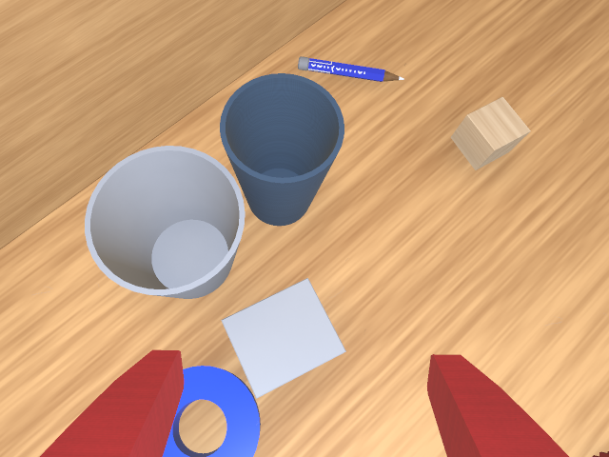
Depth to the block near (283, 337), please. roughly 25.8 cm
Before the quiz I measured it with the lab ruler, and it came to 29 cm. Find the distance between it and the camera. 29 cm
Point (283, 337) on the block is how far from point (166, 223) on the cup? roughly 13.7 cm
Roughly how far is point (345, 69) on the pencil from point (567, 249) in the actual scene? roughly 24 cm
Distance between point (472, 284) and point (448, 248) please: roughly 3.3 cm
